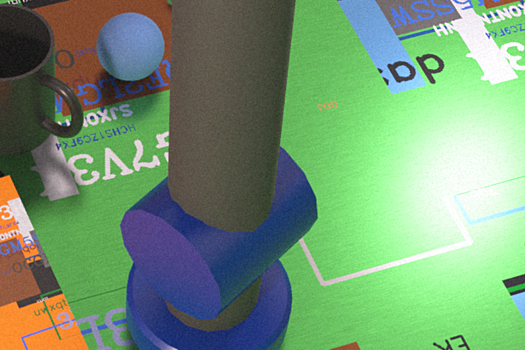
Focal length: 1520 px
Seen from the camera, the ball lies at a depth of 1.24 m.
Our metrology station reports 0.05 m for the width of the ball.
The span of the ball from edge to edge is 0.05 m.
